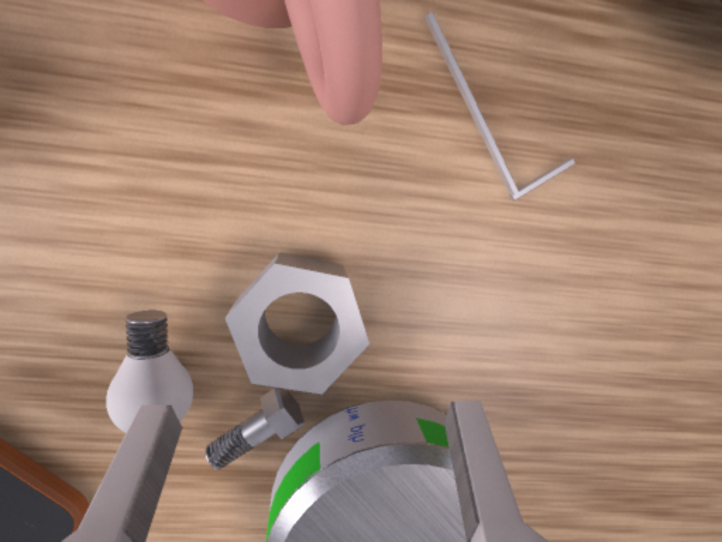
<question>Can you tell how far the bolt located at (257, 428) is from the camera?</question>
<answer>142mm</answer>
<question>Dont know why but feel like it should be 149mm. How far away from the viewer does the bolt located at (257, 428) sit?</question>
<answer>142mm</answer>
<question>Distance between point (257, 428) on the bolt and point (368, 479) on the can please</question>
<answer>42mm</answer>
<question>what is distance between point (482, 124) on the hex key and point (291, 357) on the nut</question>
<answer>99mm</answer>
